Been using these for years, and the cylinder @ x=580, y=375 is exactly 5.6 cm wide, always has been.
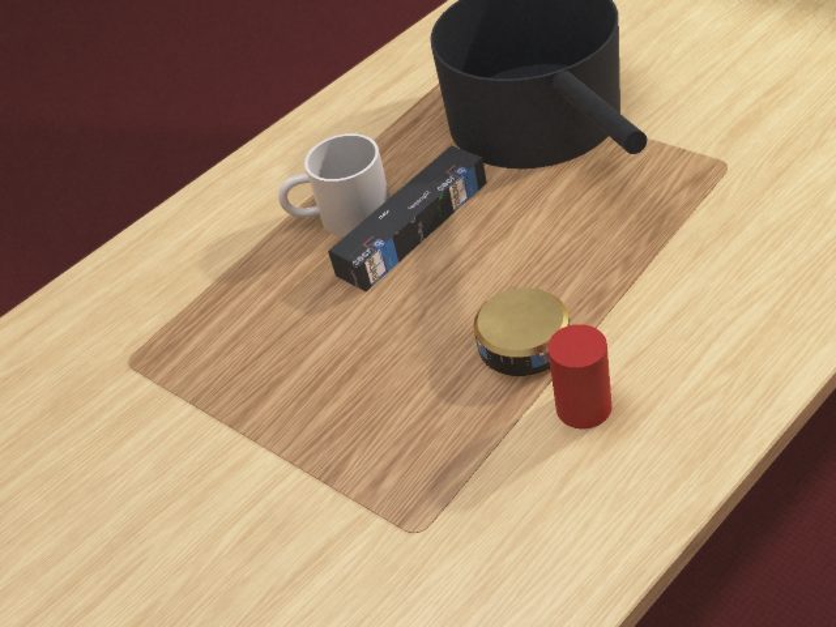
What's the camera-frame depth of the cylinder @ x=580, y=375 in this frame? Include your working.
Actual size = 5.6 cm (given)
Opposite edges: (553, 378), (609, 373)
Size in the image = sqrt((609 - 553)^2 + (378 - 373)^2) = 56 px
Focal length: about 1100 px
Depth = focal length * actual size / size in the image = 1100 * 5.6 / 56 = 110.0 cm
